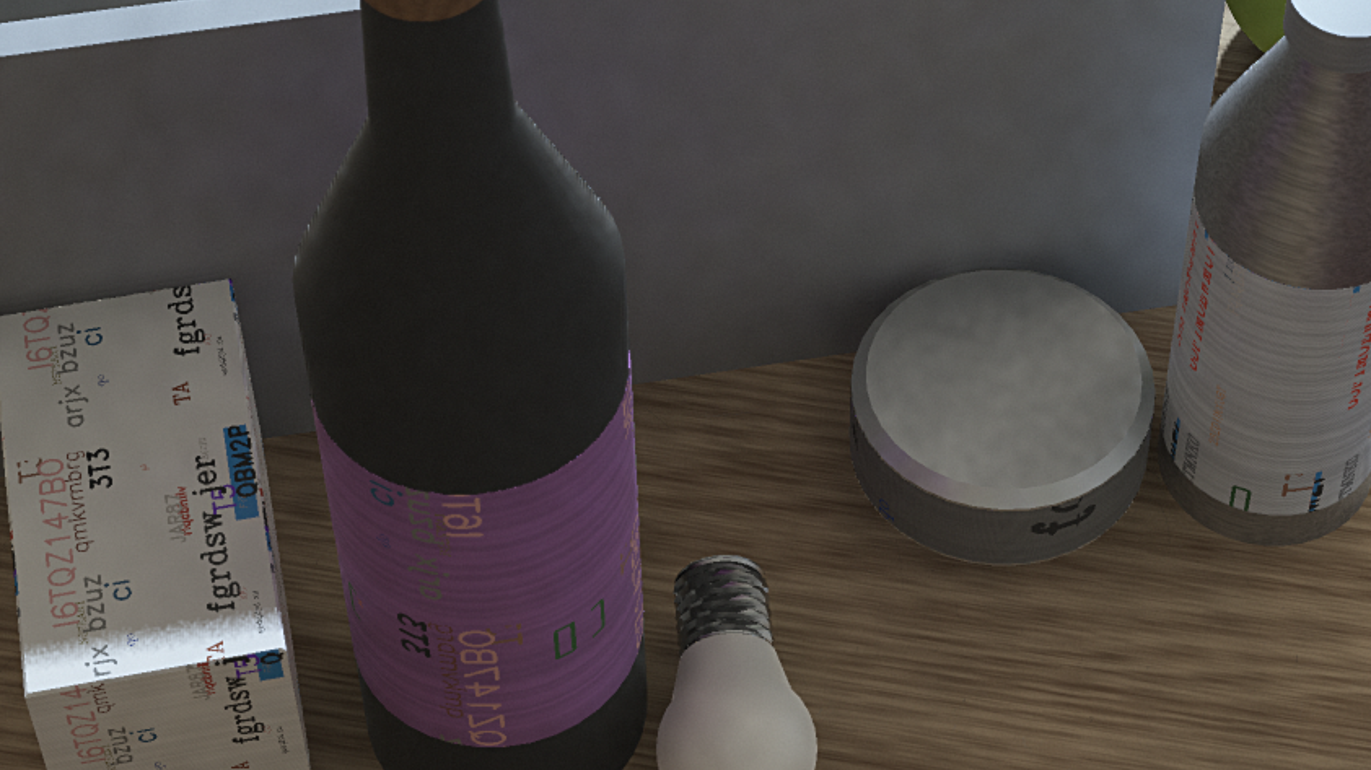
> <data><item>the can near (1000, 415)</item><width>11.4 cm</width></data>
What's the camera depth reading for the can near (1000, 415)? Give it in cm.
roughly 130.7 cm
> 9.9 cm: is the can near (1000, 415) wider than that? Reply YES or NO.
YES
